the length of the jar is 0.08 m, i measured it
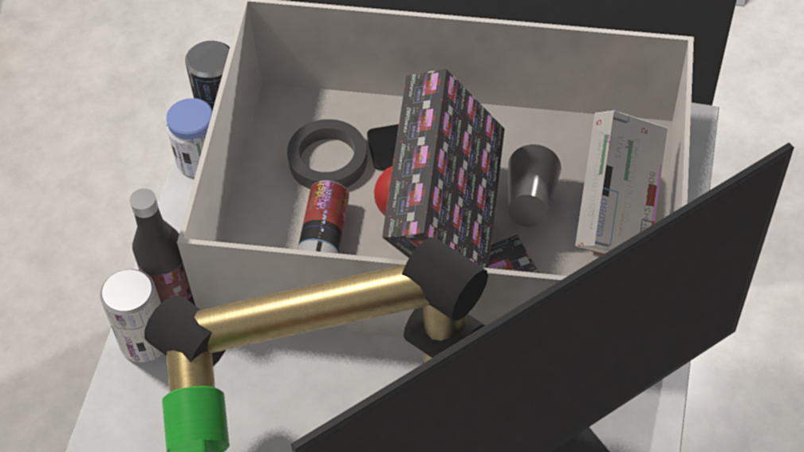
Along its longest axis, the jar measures 0.08 m.
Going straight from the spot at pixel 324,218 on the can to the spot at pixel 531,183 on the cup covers 0.24 m.
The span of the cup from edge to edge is 0.05 m.
